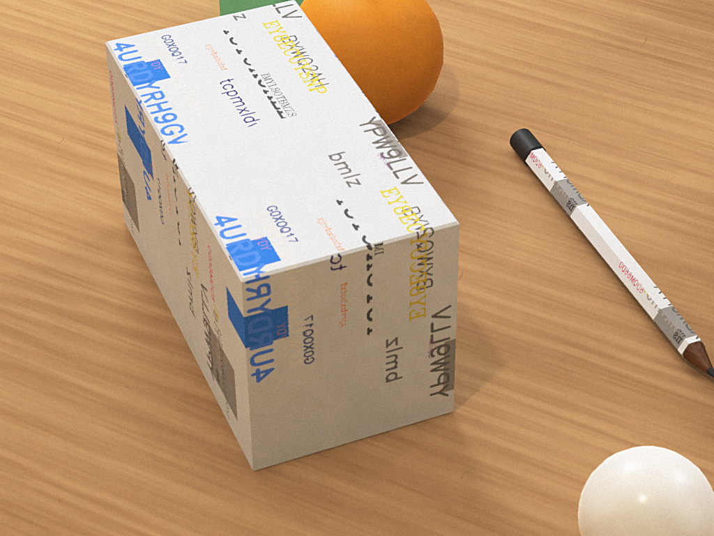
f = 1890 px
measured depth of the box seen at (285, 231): 0.553 m
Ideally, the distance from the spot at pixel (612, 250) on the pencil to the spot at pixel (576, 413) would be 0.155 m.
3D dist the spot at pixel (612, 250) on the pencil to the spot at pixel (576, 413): 0.075 m
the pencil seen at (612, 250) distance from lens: 0.654 m
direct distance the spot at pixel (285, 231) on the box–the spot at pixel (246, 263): 0.018 m
